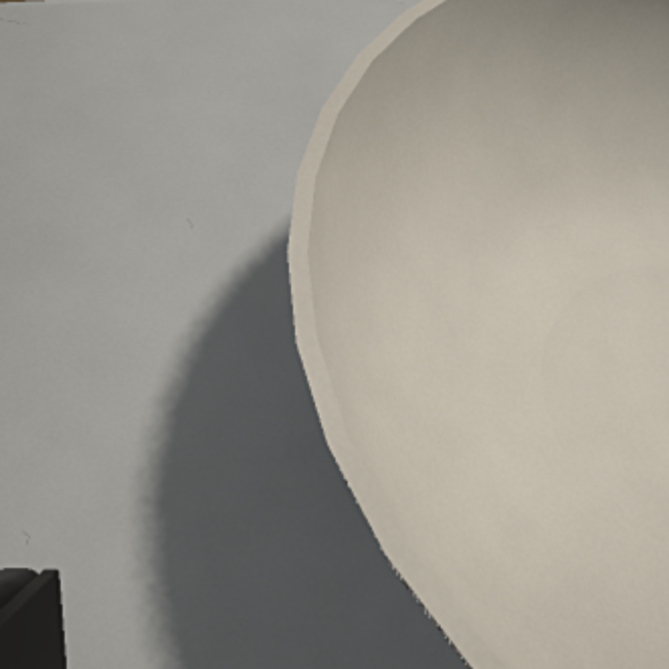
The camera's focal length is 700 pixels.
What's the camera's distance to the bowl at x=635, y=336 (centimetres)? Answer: 16.1
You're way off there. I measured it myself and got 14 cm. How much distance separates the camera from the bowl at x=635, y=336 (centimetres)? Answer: 14
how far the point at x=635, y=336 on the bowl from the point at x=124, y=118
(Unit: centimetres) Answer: 12.5
